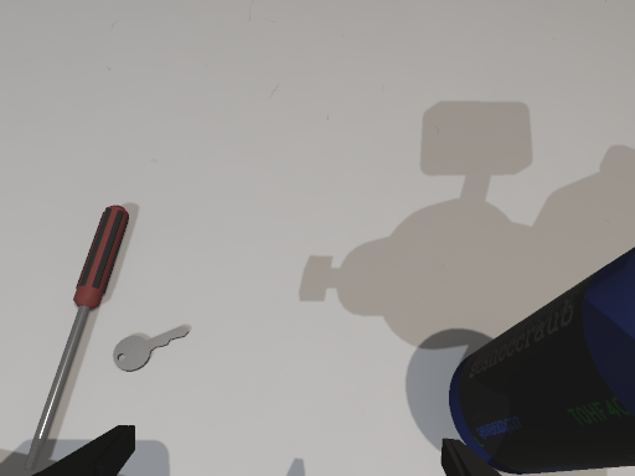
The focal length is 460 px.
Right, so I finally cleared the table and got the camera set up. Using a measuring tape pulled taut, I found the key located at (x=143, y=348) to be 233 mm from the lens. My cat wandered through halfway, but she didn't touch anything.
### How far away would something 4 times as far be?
That comes to 932 mm.

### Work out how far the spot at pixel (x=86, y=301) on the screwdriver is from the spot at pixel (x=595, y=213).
The direct distance between the spot at pixel (x=86, y=301) on the screwdriver and the spot at pixel (x=595, y=213) works out to 326 mm.

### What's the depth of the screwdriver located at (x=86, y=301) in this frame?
The camera is separated from the screwdriver located at (x=86, y=301) by 233 mm.

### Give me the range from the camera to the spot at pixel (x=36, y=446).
The range from the camera to the spot at pixel (x=36, y=446) is 201 mm.

